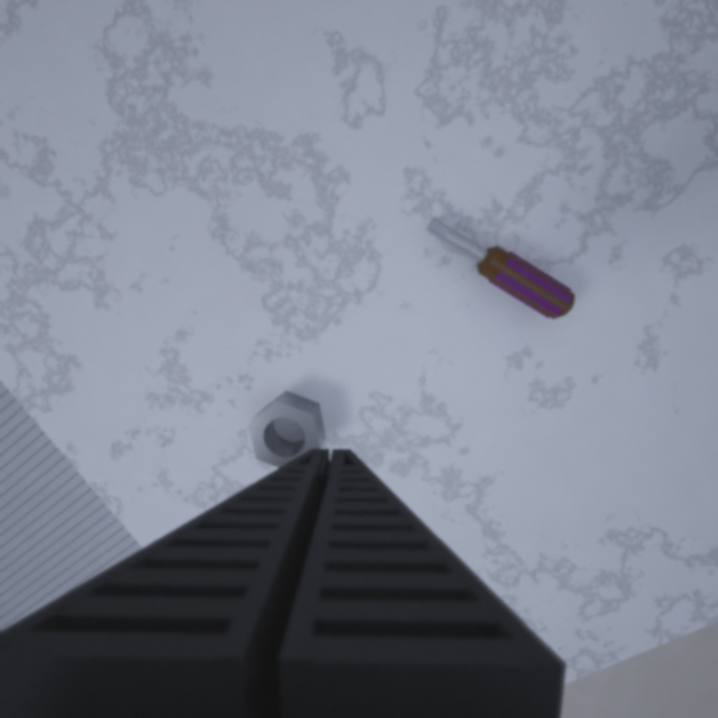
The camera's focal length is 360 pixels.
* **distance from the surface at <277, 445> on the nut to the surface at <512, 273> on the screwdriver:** 163 millimeters
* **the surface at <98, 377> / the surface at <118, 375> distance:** 14 millimeters
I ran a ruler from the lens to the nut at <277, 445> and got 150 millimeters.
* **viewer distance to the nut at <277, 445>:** 150 millimeters
